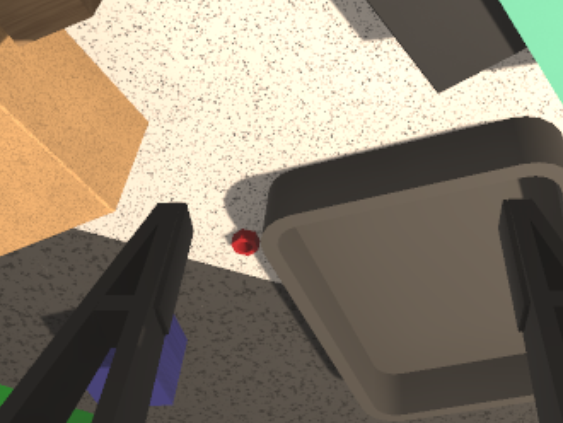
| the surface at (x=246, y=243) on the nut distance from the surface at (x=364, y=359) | 11.6 cm. |
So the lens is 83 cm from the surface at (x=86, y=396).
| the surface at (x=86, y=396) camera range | 83 cm. |
